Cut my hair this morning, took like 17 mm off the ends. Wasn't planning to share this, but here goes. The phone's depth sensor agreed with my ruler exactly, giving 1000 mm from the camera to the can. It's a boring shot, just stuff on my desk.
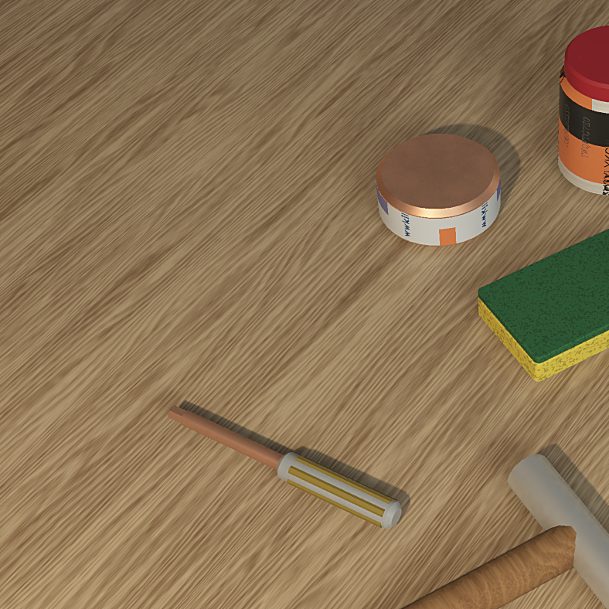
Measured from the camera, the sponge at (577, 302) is 941 mm away.
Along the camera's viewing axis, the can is 1000 mm out.
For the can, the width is 81 mm.
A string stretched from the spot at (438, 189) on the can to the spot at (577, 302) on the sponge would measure 129 mm.
